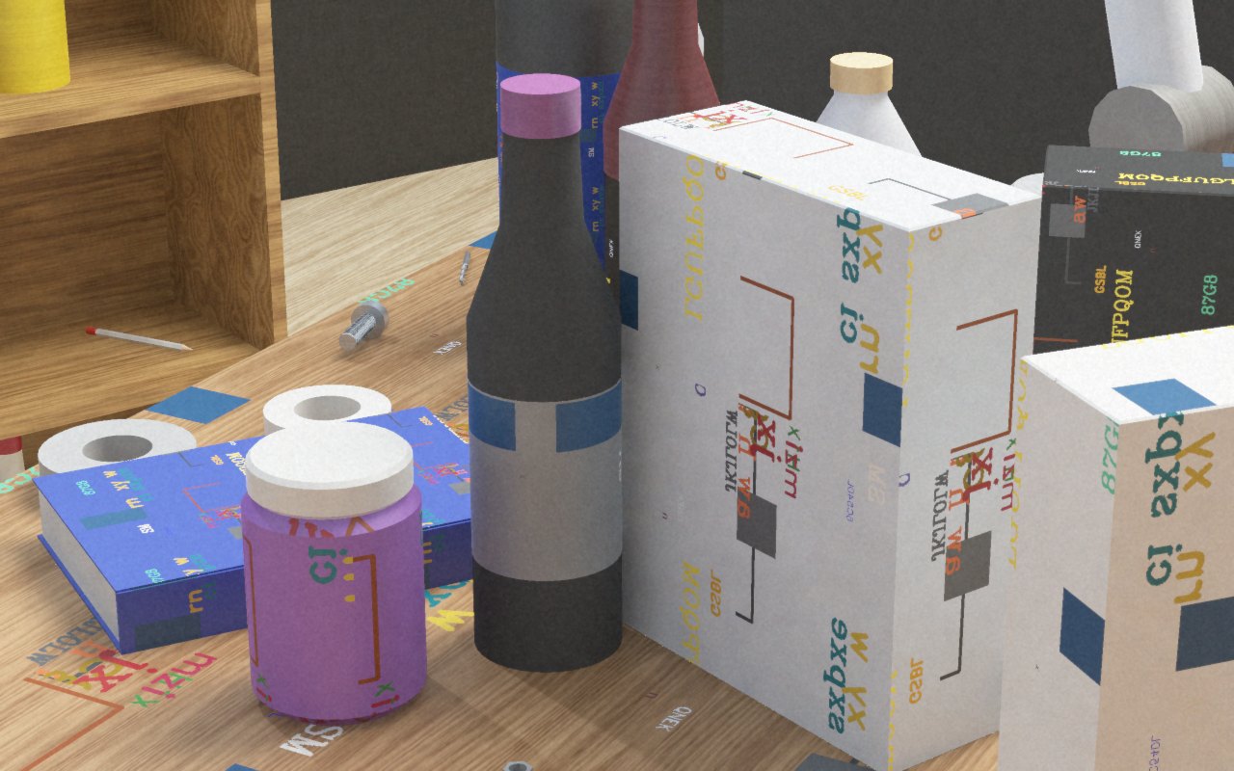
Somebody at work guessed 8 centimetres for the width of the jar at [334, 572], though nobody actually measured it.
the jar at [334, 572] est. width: 7 centimetres
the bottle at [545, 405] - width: 6 centimetres
